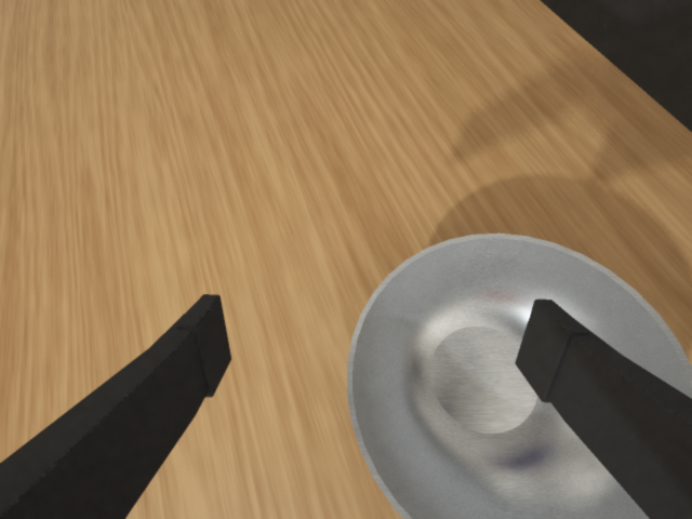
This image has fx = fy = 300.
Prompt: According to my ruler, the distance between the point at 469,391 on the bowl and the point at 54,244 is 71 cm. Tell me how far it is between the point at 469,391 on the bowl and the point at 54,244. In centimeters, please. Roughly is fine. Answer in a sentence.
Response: I'll go with the given 71 cm.

